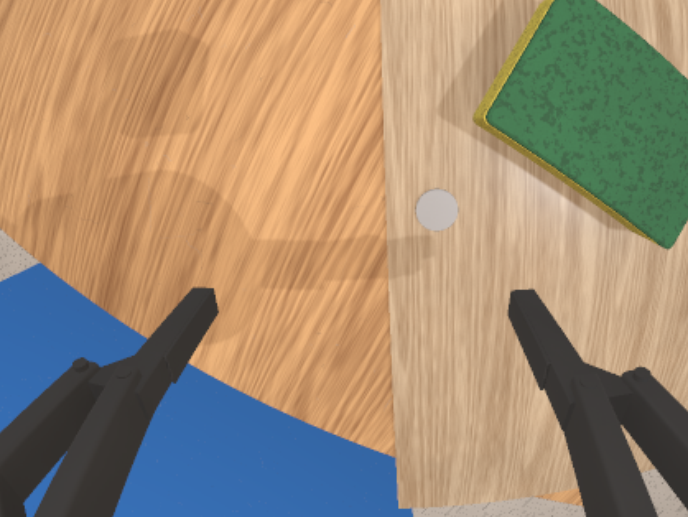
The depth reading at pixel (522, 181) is 0.173 m.
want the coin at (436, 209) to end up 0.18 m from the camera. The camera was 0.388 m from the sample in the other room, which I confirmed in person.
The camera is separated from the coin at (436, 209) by 0.179 m.
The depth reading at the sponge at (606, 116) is 0.129 m.
